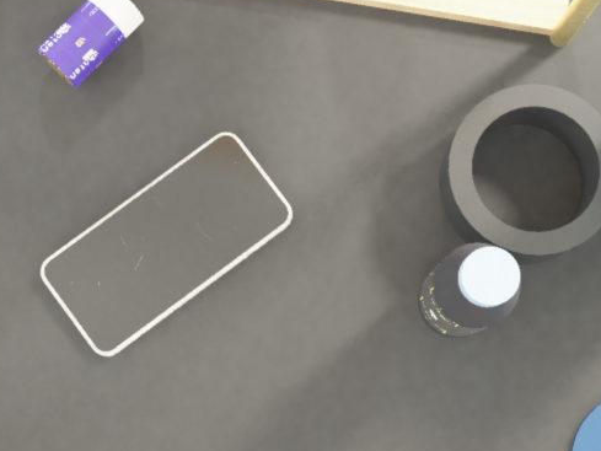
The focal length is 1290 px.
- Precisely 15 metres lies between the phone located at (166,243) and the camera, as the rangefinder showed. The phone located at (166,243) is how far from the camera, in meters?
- I think there's been a mix-up: it looks like 0.796 metres, not 15 metres.
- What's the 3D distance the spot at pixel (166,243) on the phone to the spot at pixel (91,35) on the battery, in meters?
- 0.136 metres.
